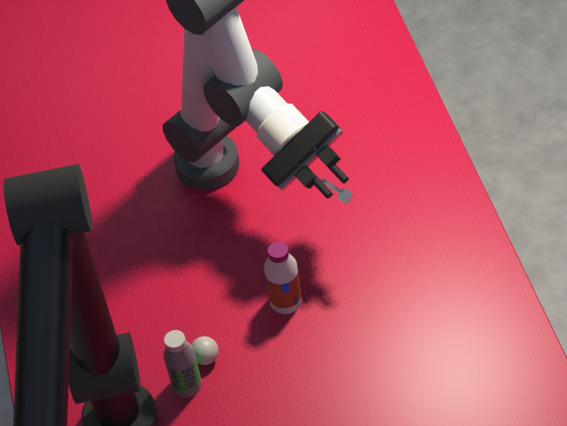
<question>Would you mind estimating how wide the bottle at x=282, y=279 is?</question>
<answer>0.05 metres</answer>
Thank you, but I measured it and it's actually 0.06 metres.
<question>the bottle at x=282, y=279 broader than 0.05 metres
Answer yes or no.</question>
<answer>yes</answer>
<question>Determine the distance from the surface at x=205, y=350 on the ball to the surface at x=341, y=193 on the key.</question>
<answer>0.39 metres</answer>
